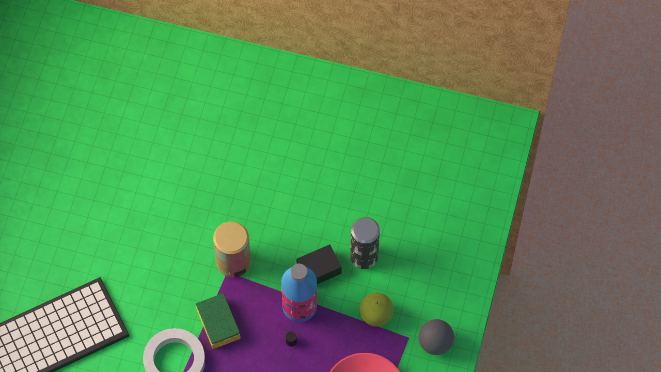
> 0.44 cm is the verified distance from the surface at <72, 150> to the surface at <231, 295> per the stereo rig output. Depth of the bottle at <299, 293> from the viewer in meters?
3.76 meters
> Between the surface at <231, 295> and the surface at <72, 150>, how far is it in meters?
That 0.44 cm doesn't fit this picture. I'd estimate 0.44 meters.
